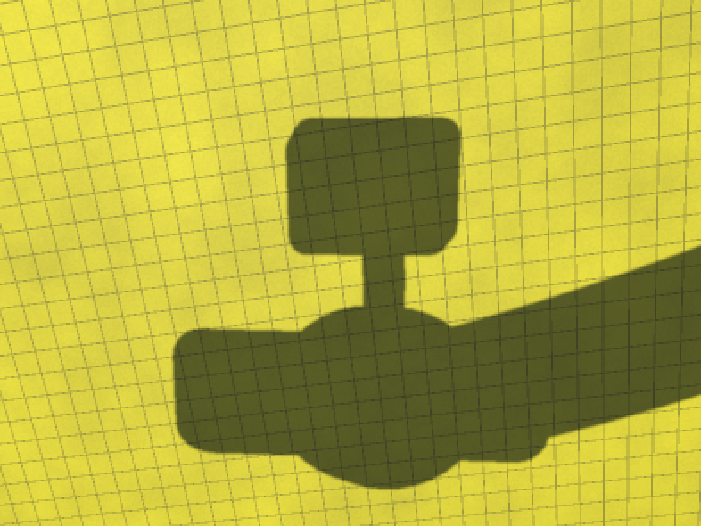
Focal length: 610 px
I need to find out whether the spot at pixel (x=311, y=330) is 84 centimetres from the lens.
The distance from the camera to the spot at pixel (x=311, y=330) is 23 centimetres.
